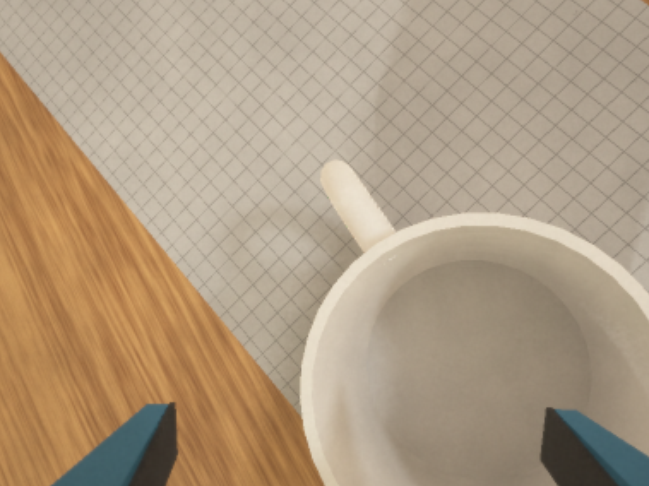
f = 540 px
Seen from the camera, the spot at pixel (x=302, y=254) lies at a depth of 225 millimetres.
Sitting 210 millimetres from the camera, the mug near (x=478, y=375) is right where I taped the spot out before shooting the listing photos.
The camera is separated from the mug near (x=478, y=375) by 210 millimetres.
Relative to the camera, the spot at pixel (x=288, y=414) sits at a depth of 231 millimetres.
